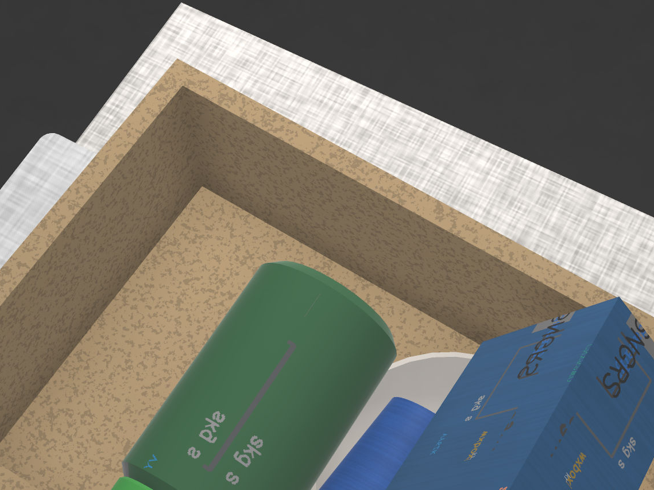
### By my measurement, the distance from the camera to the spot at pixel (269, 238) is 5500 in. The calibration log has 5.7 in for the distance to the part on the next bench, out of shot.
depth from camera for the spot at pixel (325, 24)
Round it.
about 80 in

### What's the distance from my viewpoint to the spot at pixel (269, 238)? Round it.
About 33 in, going by the photo. Is 5500 in a typo?

